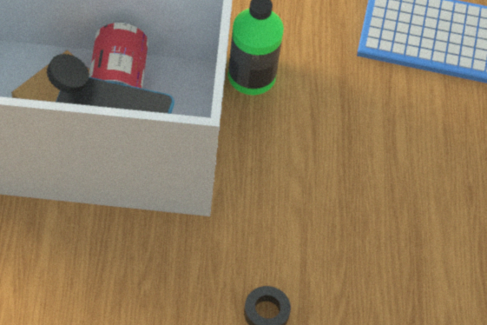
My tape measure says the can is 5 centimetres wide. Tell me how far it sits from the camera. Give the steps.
True size ≈ 5.0 cm (as stated)
Opposite edges: (94, 48), (146, 57)
Apparent size = √((146 − 94)² + (57 − 48)²) = 53 px
Focal length ≈ 1230 px
Depth = focal length × true size / apparent size = 1230 × 5.0 / 53 = 116.0 cm
